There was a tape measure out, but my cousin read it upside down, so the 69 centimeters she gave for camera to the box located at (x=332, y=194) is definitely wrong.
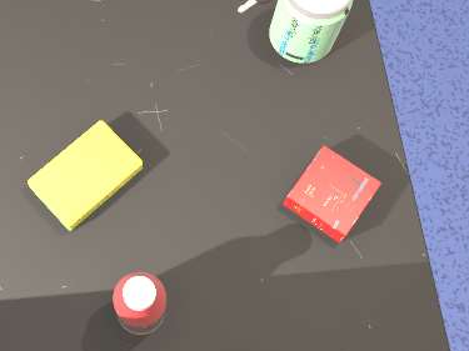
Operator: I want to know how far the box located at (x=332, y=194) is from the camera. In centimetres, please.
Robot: 76.4
